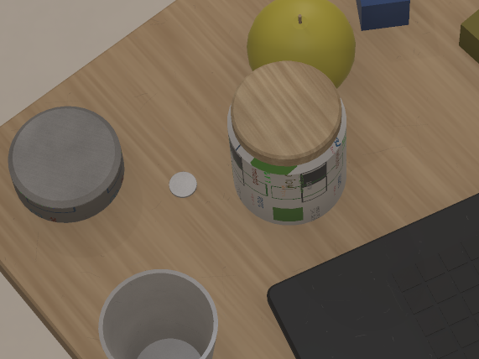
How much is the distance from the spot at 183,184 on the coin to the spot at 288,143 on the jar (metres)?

Approximately 0.14 meters.

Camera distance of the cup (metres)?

Approximately 1.45 meters.

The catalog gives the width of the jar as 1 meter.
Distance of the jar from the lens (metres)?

Approximately 1.41 meters.

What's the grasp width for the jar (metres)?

I think there's been a mix-up: it looks like 0.08 meters, not 1 meter.

